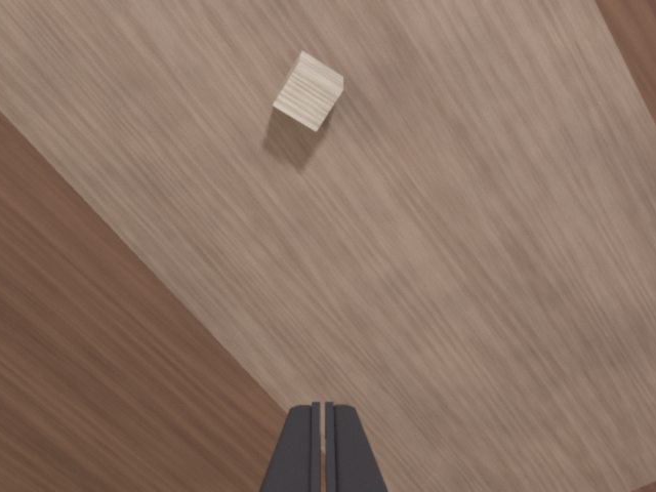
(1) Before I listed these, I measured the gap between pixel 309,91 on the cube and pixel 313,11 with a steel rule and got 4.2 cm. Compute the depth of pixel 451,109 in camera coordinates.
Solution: 35.6 cm
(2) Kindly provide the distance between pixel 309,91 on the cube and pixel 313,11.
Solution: 4.2 cm
